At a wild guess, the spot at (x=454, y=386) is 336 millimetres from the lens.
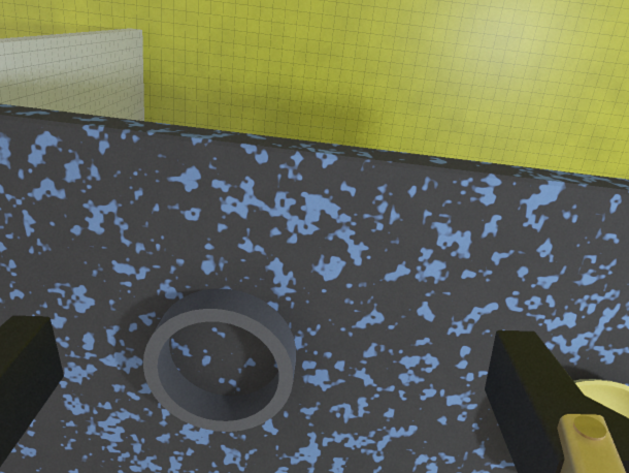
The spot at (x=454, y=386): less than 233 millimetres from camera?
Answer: no
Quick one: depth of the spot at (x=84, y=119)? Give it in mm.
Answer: around 300 millimetres
